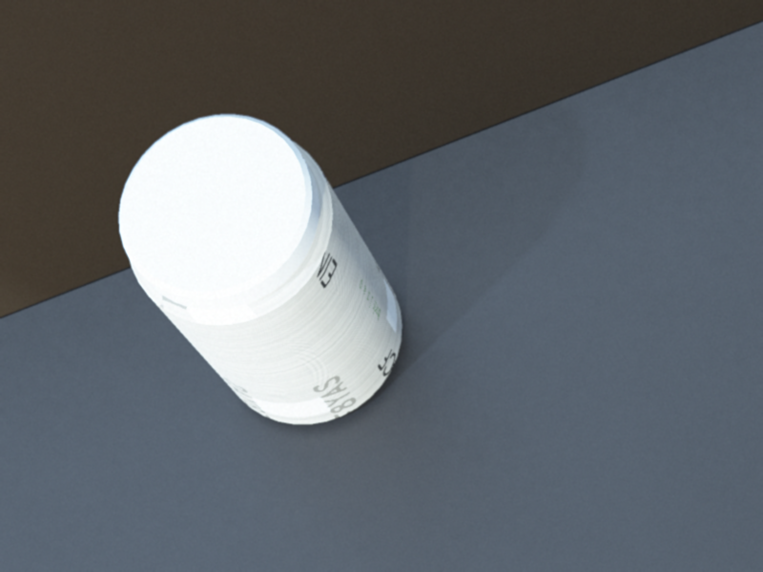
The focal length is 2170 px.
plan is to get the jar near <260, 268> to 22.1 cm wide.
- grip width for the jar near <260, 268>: 7.7 cm
